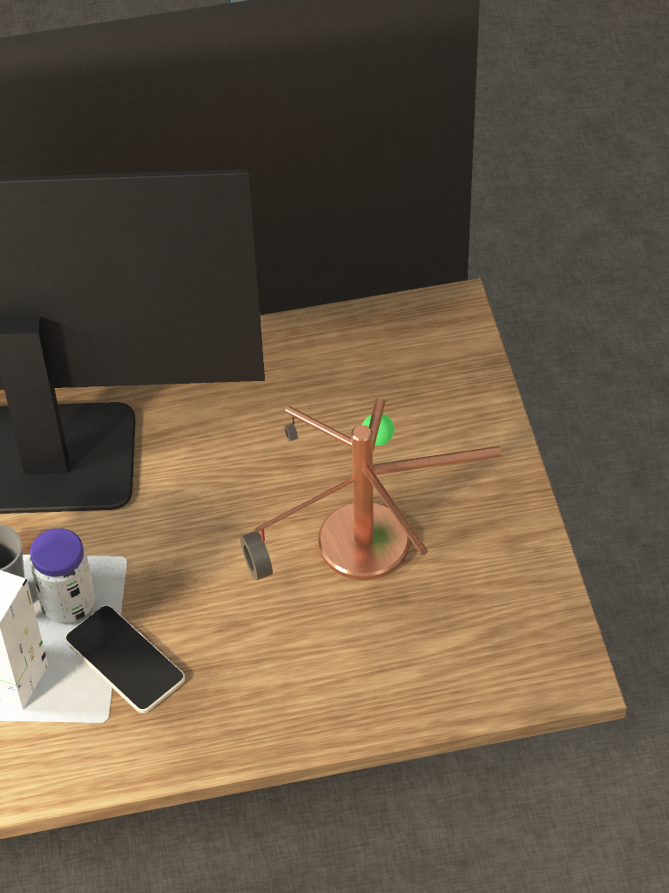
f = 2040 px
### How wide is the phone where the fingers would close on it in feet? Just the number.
0.2

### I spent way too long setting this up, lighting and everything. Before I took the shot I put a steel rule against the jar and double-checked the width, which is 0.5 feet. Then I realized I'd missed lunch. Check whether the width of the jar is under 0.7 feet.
Yes.

